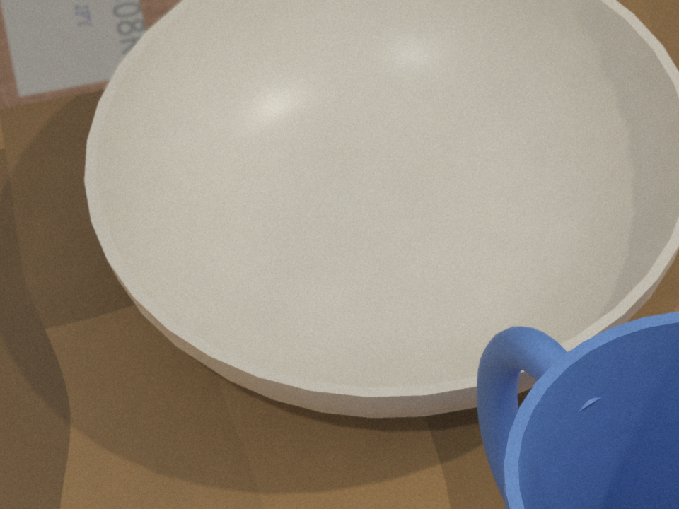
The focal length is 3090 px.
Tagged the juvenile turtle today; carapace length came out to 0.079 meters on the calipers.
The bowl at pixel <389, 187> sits 0.857 meters from the camera.
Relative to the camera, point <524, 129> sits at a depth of 0.863 meters.
